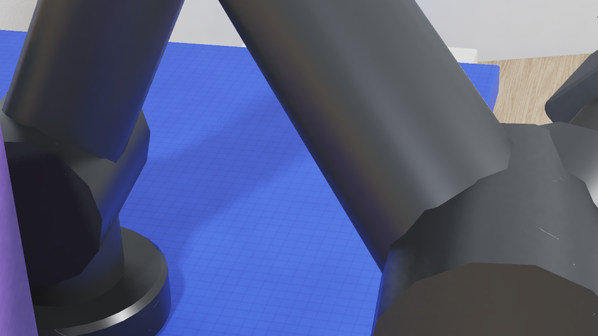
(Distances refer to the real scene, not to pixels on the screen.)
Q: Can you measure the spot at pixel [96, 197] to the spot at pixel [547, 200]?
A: ~32 centimetres.
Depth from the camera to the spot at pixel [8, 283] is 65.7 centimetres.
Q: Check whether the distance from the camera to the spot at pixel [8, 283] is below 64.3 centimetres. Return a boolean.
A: False
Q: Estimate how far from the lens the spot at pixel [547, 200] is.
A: ~51.2 centimetres.
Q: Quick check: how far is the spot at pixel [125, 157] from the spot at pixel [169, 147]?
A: ~27.6 centimetres.
